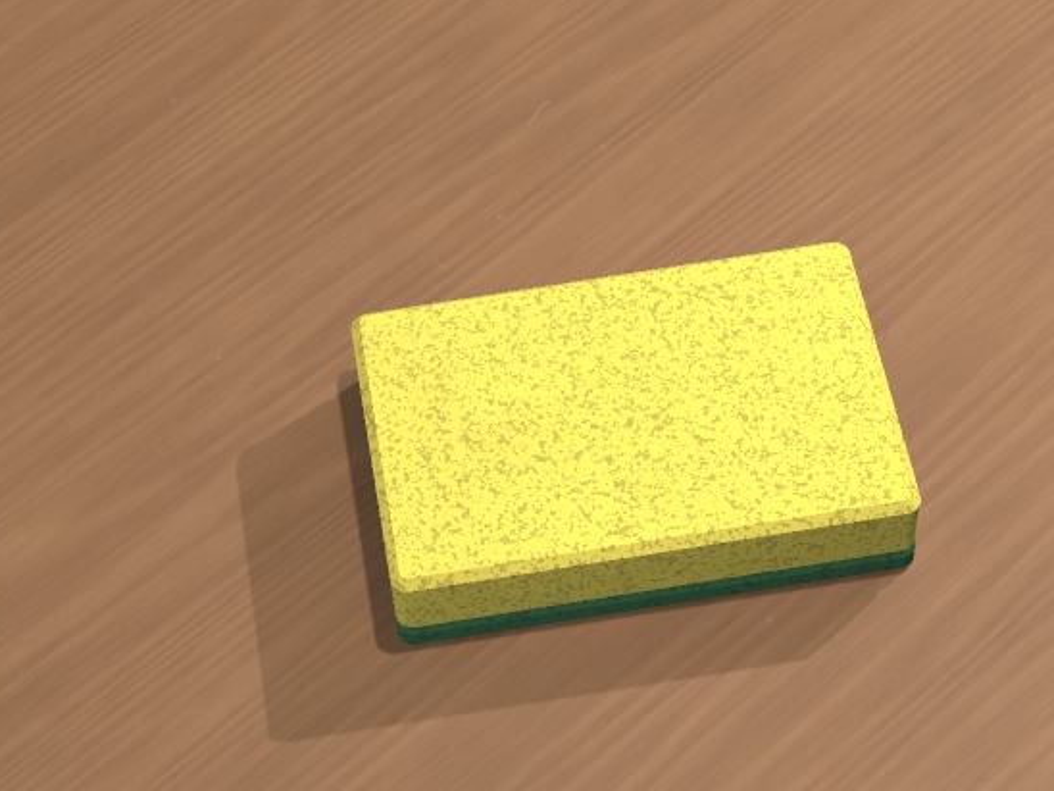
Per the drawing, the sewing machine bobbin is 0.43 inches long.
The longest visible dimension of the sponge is 4 inches.
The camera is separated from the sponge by 24 inches.
